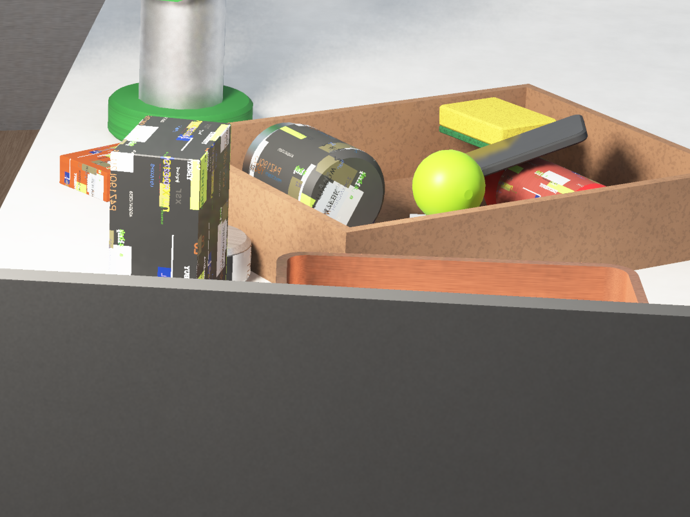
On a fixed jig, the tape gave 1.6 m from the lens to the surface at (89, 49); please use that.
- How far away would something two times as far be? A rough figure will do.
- 3.2 m
